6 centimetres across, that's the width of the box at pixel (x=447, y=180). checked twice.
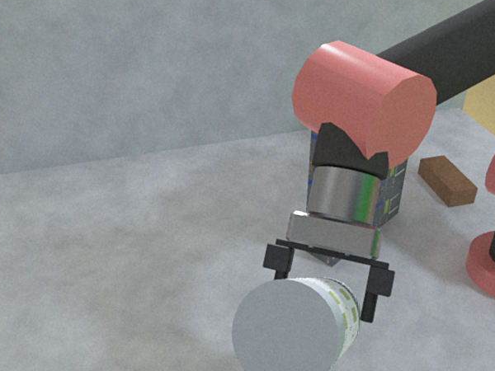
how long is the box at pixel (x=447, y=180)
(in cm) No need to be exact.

It's 12 centimetres long.

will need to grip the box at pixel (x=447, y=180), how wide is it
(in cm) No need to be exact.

6 centimetres

